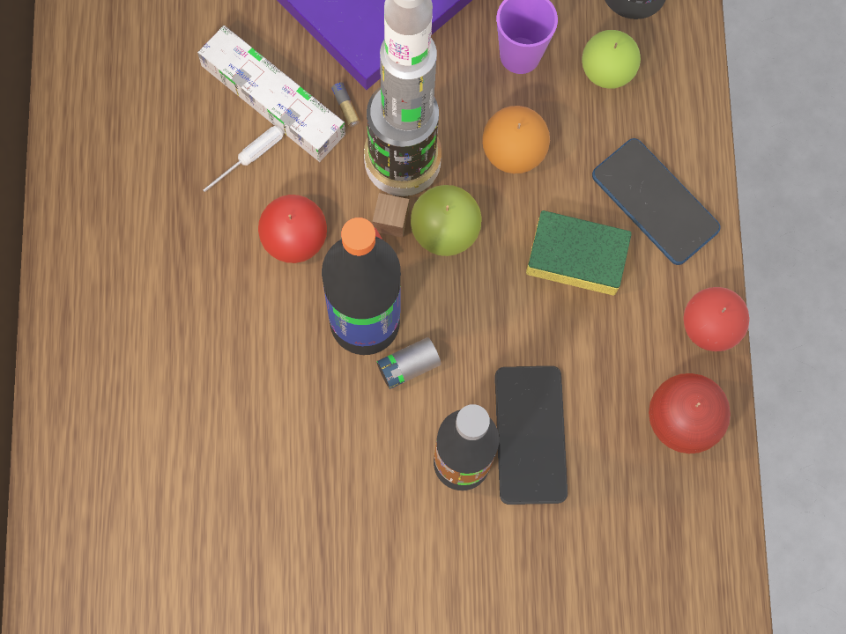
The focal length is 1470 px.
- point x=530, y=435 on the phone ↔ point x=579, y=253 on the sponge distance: 20 cm.
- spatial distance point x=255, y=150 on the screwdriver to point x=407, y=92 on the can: 28 cm.
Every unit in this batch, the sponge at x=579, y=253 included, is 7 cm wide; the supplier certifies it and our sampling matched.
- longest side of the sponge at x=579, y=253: 10 cm.
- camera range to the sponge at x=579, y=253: 156 cm.
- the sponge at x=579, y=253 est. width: 7 cm.
